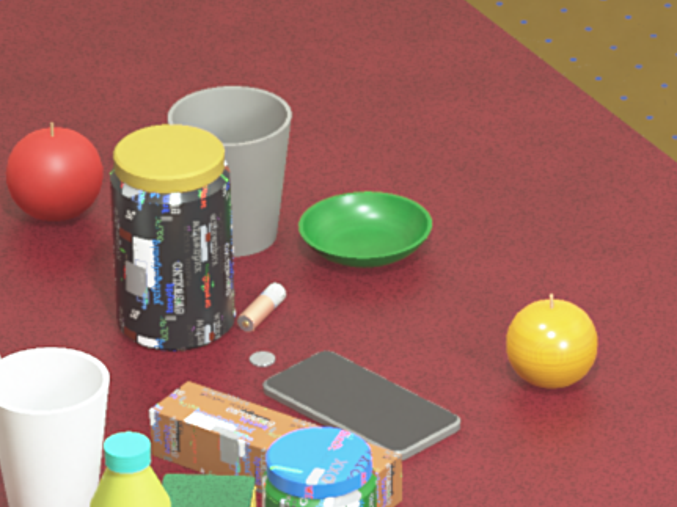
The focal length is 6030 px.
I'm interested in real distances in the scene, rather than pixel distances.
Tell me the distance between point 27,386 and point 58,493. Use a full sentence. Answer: A straight line from point 27,386 to point 58,493 would be 0.08 m long.
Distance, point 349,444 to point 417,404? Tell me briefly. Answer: Straight-line distance, point 349,444 to point 417,404: 0.27 m.
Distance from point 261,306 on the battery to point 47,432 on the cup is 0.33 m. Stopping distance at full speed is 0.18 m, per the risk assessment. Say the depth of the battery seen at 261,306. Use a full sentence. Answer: The distance between the lens and the battery seen at 261,306 is 4.44 m.
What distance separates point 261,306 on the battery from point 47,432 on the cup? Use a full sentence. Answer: The direct distance between point 261,306 on the battery and point 47,432 on the cup works out to 0.33 m.
